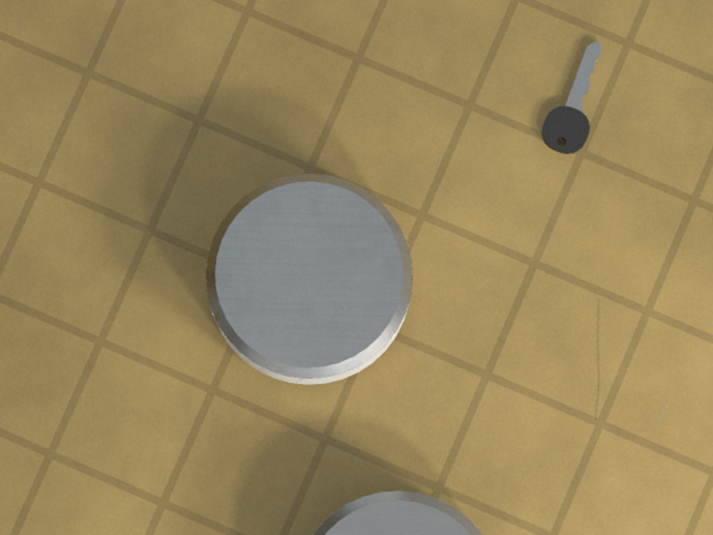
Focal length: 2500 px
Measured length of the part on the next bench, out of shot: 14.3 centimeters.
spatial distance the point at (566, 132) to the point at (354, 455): 16.4 centimeters.
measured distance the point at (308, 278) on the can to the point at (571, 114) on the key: 13.8 centimeters.
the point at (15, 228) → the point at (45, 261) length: 1.9 centimeters.
